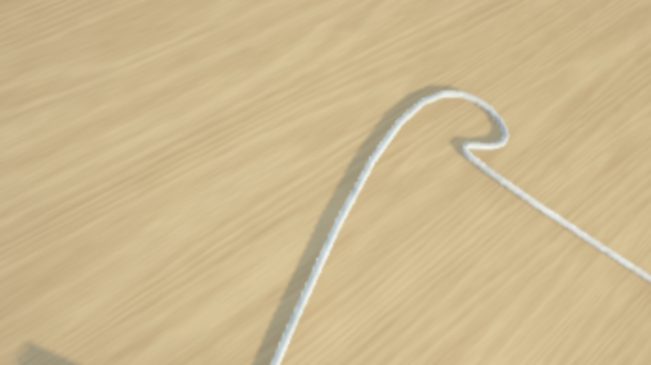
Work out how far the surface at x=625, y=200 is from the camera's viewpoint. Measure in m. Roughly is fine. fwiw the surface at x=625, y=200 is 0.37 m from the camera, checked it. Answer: 0.37 m
